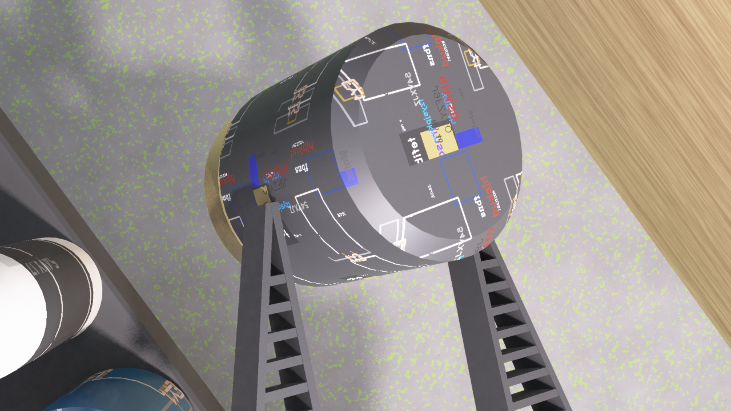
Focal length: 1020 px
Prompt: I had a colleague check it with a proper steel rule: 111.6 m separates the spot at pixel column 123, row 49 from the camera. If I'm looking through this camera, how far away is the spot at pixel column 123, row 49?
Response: It looks closer to 111.6 centimetres, so I'd double-check that 111.6 m.

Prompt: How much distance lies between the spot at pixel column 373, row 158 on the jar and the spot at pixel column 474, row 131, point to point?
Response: approximately 4.3 centimetres

